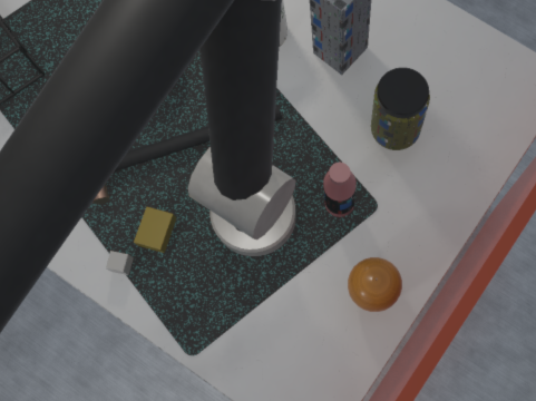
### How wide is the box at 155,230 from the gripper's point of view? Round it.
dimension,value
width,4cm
4cm

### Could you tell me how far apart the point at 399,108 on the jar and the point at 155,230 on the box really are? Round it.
Straight line: 34cm.

